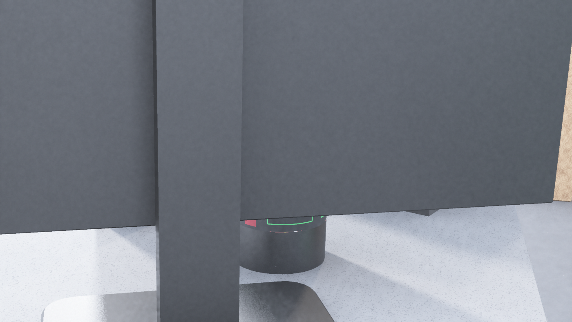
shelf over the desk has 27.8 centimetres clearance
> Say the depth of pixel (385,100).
61.9 centimetres
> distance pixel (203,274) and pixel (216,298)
2 centimetres
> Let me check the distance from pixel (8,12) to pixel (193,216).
17.5 centimetres
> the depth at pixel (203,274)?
59.4 centimetres
